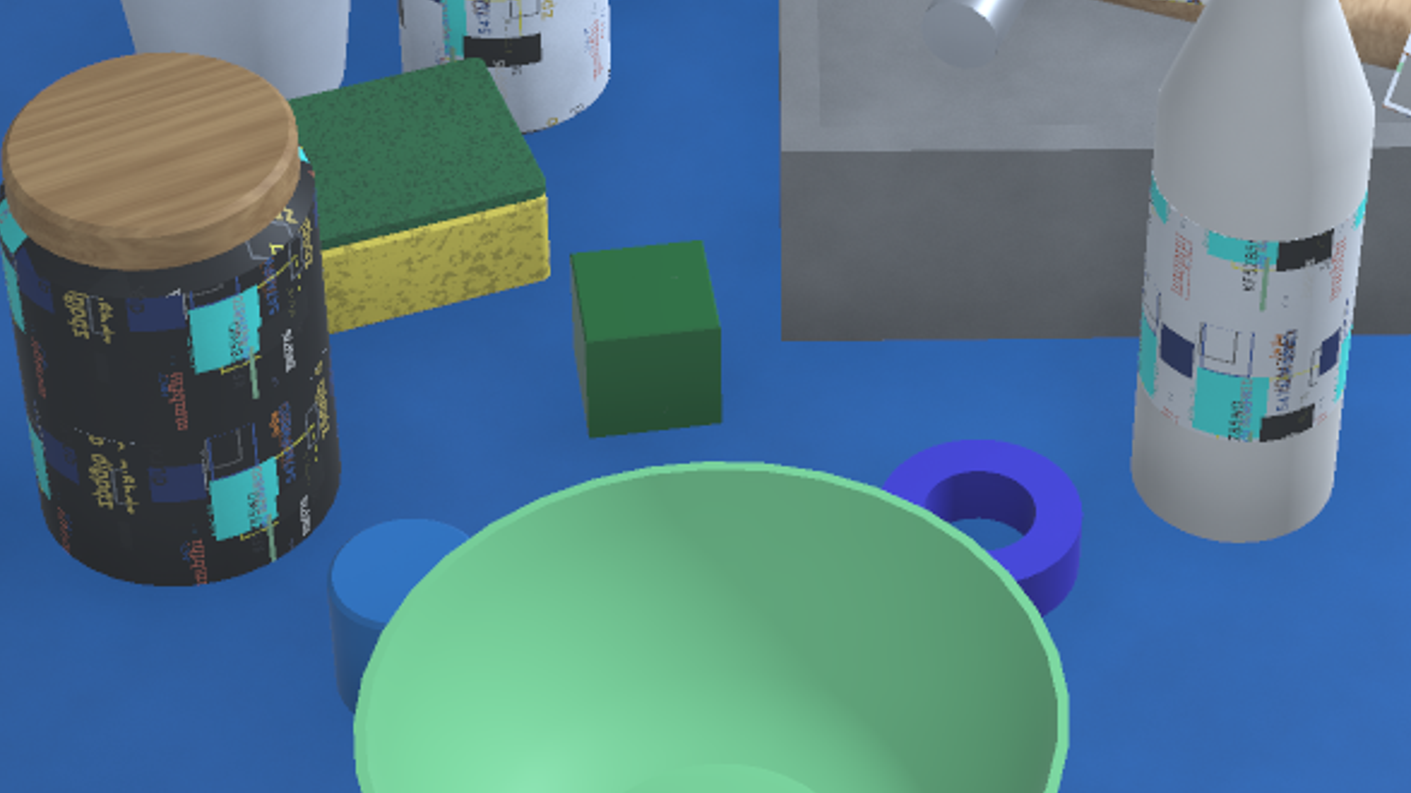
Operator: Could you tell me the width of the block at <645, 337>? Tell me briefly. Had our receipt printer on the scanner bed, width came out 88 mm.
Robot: 42 mm wide.
